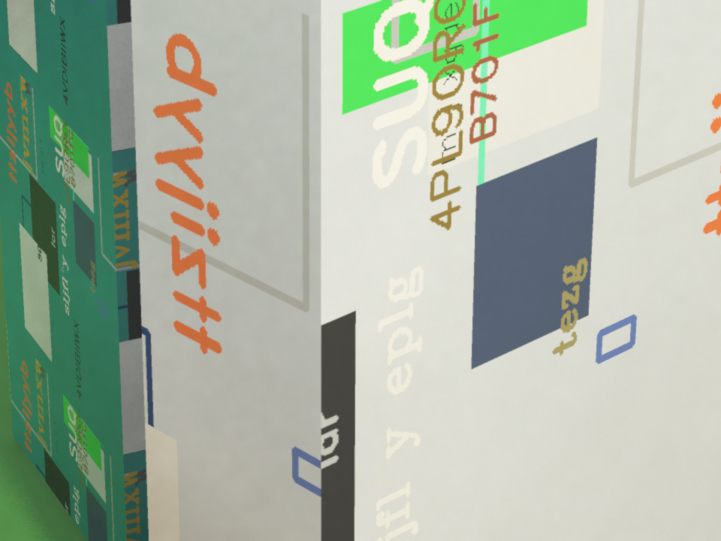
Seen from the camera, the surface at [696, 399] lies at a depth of 59.6 cm.
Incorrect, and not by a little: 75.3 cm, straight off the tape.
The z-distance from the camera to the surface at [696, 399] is 75.3 cm.
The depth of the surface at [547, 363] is 69.9 cm.
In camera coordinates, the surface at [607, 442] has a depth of 73 cm.
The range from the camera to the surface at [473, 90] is 64.3 cm.
